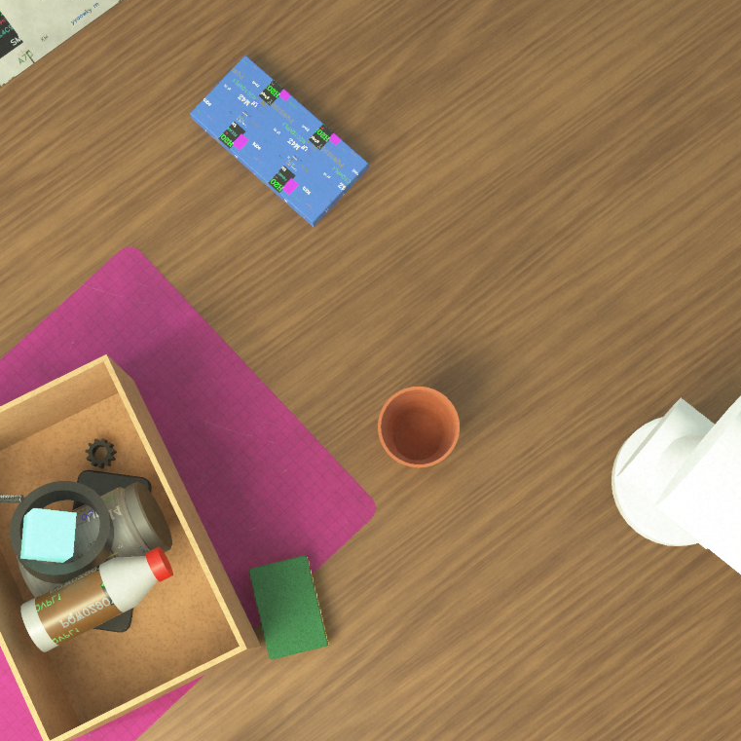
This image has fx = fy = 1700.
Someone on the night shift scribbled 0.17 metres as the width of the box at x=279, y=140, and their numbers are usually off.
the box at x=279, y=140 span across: 0.09 metres
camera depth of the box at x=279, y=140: 1.76 metres
